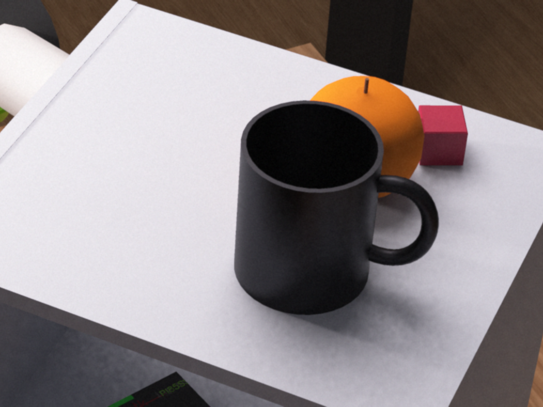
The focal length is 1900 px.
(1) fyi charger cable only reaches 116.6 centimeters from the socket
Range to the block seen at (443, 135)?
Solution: 118.4 centimeters
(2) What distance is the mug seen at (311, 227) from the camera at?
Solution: 105 centimeters
